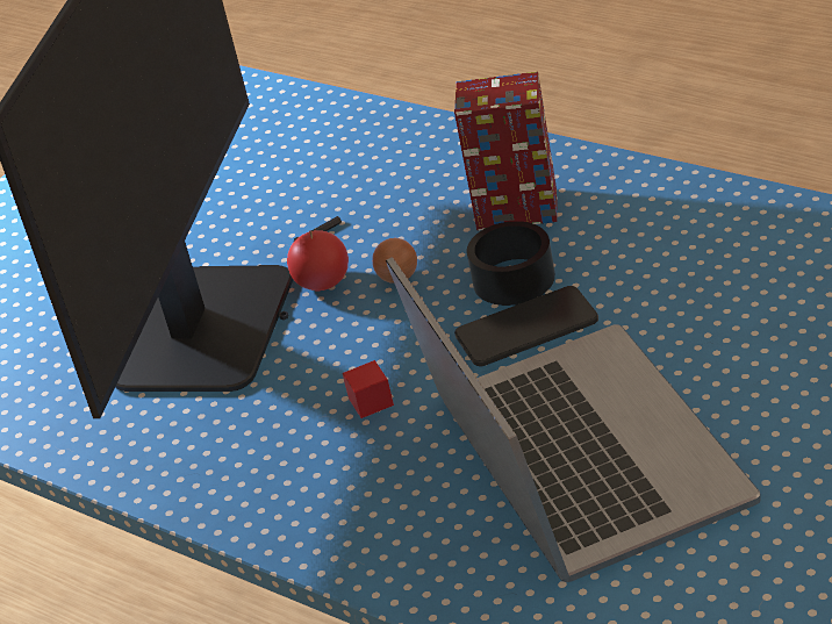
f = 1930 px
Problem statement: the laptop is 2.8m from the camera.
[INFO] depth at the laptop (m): 2.8
